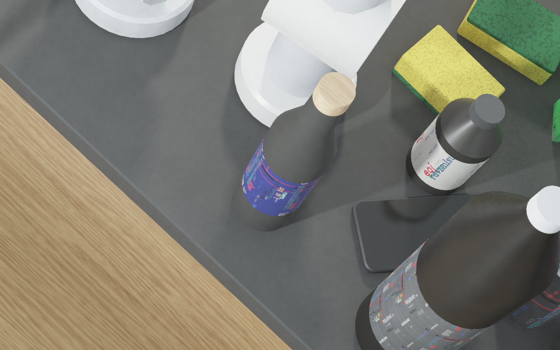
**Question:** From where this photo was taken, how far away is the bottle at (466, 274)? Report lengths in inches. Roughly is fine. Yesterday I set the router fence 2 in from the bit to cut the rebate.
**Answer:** 34 in

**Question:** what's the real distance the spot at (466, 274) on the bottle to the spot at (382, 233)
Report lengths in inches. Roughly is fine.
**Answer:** 10 in

